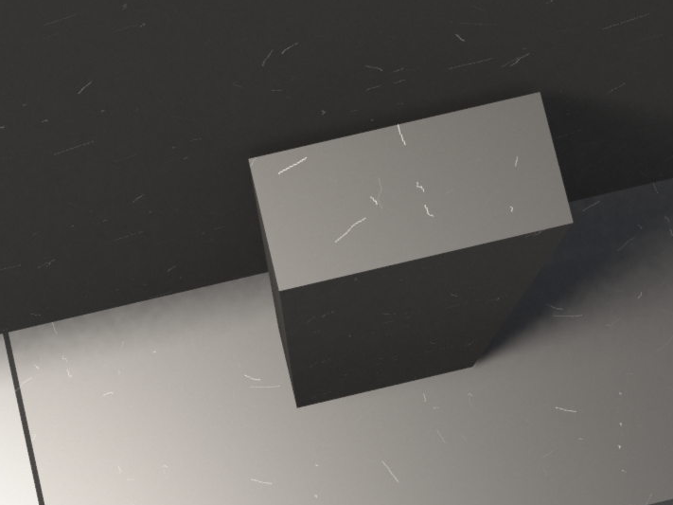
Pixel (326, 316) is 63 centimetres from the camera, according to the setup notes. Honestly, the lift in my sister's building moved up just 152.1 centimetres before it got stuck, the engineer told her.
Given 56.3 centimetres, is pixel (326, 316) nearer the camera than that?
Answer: nope
